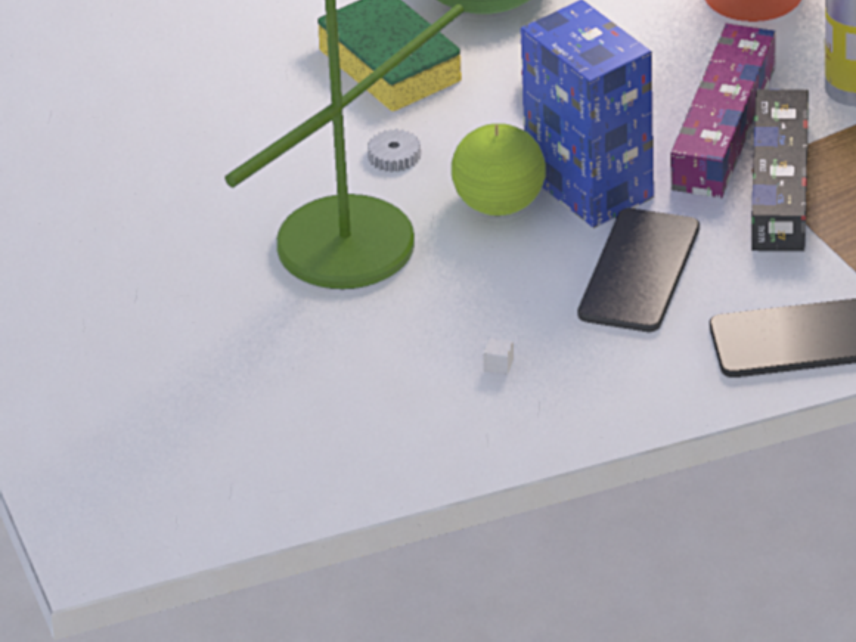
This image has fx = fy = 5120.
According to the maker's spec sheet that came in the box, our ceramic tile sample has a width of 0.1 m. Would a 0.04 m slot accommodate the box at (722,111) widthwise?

Nope.

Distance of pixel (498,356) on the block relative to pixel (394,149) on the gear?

0.29 m.

